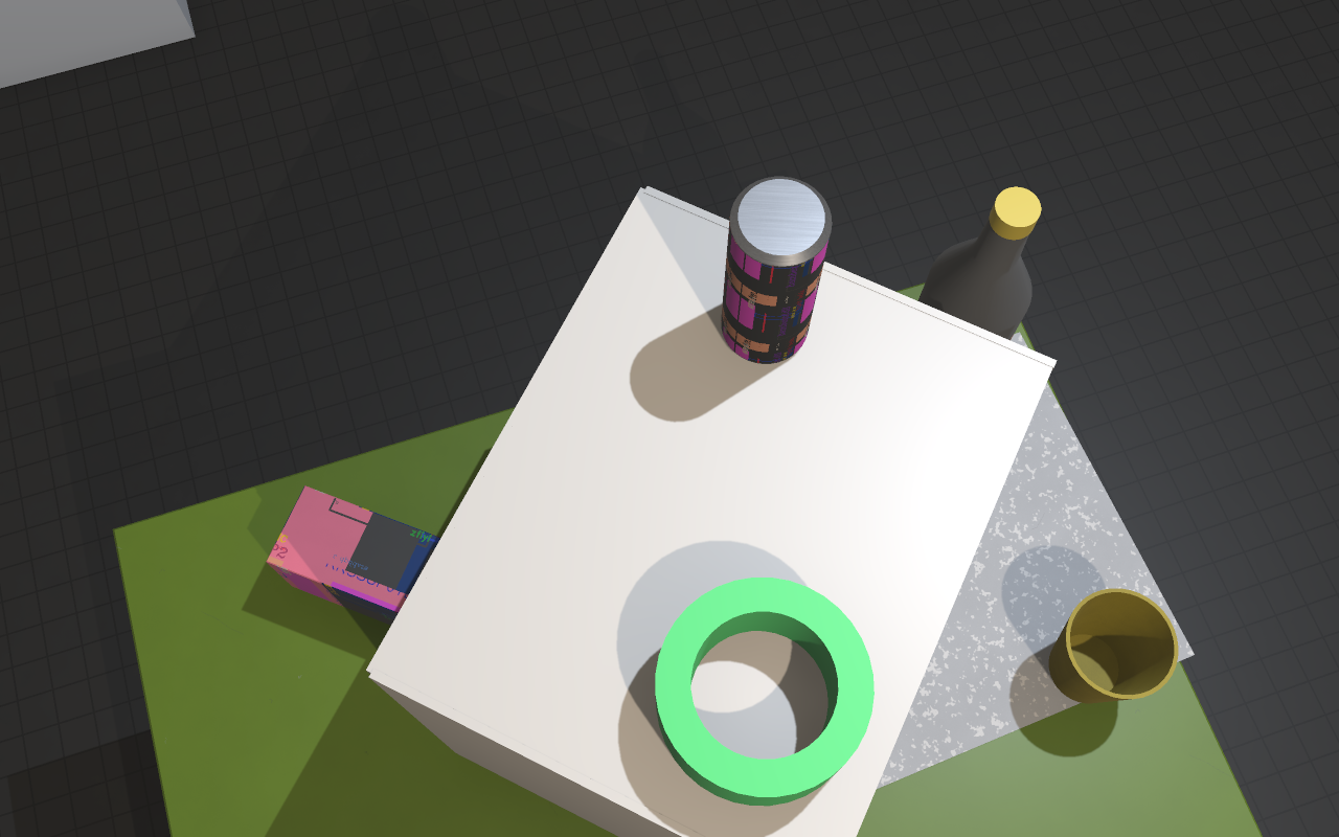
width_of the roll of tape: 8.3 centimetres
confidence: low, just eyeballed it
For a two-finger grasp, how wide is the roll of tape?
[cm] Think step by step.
Distance from the camera ≈ 69.3 cm
Edges: (655, 691), (874, 691)
Apparent size = 874 - 655 = 219 px
Focal length ≈ 1350 px
Actual size = distance from the camera * apparent size / focal length = 69.3 * 219 / 1350 = 11.2 cm
